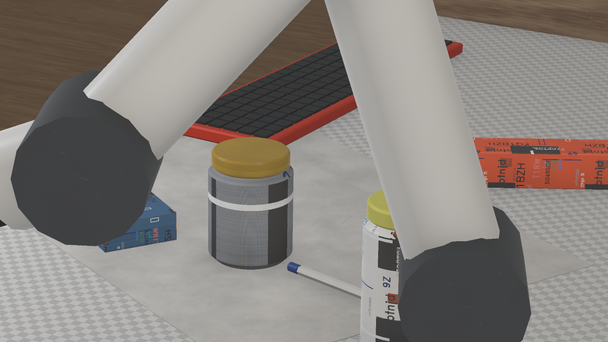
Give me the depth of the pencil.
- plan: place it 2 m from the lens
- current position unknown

1.65 m

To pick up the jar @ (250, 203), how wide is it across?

0.07 m

